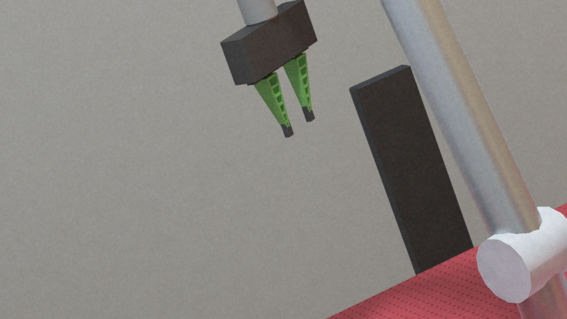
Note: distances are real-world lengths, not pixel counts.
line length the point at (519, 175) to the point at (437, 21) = 0.2 m
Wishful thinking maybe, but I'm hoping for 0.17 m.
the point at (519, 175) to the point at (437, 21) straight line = 0.2 m
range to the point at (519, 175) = 1.96 m
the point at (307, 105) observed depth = 2.23 m
